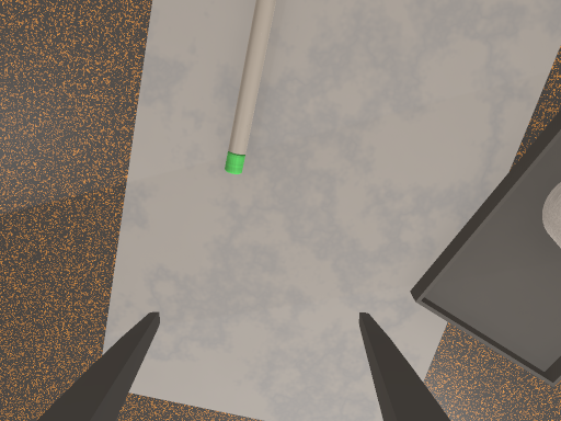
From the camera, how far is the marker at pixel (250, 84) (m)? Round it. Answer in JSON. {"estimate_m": 0.29}
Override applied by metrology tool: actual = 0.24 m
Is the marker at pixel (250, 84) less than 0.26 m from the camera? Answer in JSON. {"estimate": true}
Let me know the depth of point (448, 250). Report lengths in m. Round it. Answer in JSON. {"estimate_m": 0.27}
